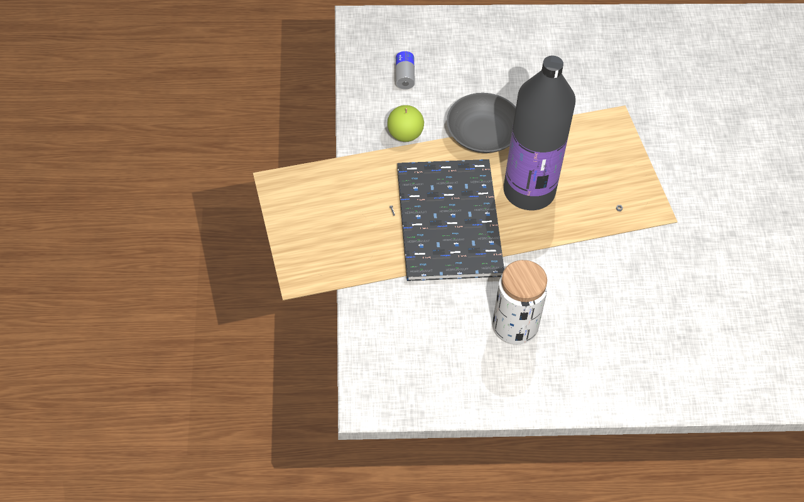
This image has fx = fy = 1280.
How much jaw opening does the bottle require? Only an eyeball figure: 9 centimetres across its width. Maybe 8 centimetres.
